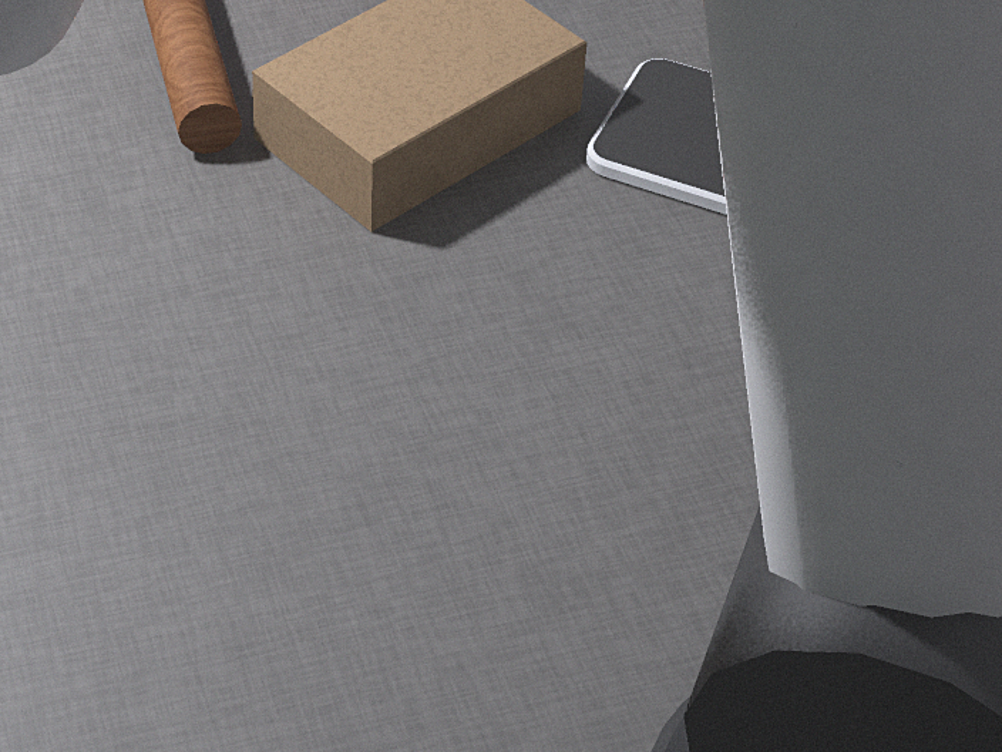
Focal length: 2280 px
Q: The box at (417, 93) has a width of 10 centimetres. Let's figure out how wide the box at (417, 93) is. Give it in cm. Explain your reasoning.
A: Physical size ≈ 10.0 cm (given)
No estimate is needed, so the answer is 10.0 cm.
